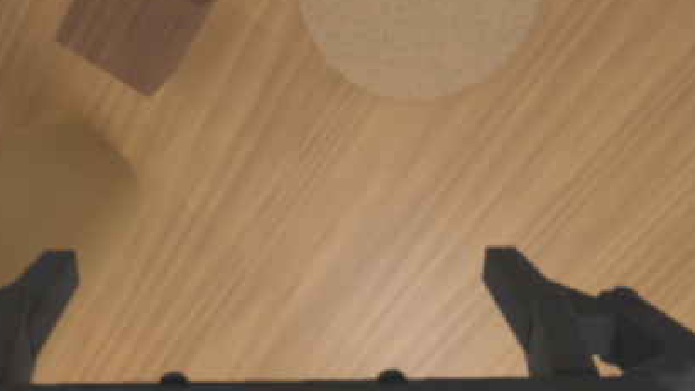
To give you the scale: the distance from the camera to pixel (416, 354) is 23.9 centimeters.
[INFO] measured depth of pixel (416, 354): 23.9 centimeters
